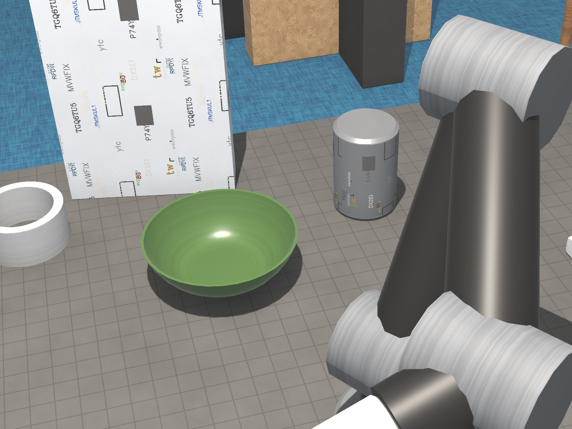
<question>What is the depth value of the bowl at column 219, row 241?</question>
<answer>Its depth is about 104 cm.</answer>
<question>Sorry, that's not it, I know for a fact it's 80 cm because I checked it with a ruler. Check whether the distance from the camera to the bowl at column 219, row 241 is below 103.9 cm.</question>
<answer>Yes.</answer>
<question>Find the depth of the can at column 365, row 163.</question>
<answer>The camera is 78.4 cm from the can at column 365, row 163.</answer>
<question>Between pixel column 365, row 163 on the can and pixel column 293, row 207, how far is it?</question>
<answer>9.2 cm</answer>
